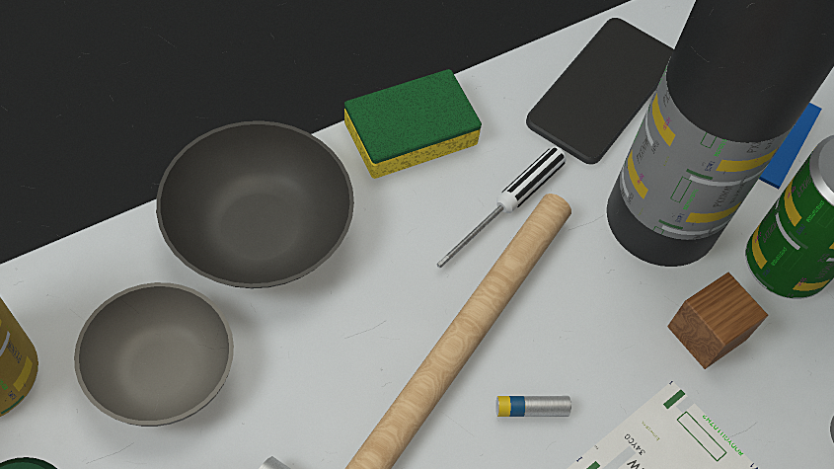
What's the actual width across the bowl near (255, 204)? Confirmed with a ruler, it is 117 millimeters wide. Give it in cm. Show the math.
Real size = 11.7 cm (your figure)
No estimate is needed, so the answer is 11.7 cm.
